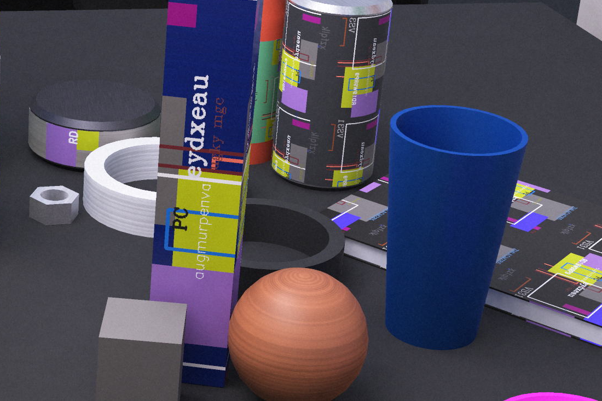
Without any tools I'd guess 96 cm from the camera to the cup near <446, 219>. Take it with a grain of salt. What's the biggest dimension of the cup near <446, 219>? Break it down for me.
Depth ≈ 82.6 cm
Opposite edges: (453, 349), (459, 106)
Apparent size = √((459 - 453)² + (349 - 106)²) = 243 px
Focal length ≈ 1580 px
Physical size = depth × apparent size / focal length = 82.6 × 243 / 1580 = 12.7 cm
